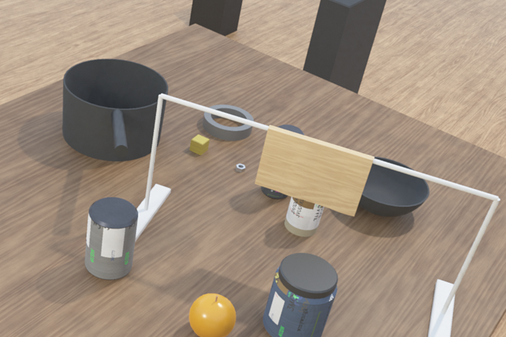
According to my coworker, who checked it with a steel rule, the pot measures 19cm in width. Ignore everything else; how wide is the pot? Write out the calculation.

Actual size = 19.0 cm, as given
No estimate is needed, so the answer is 19.0 cm.
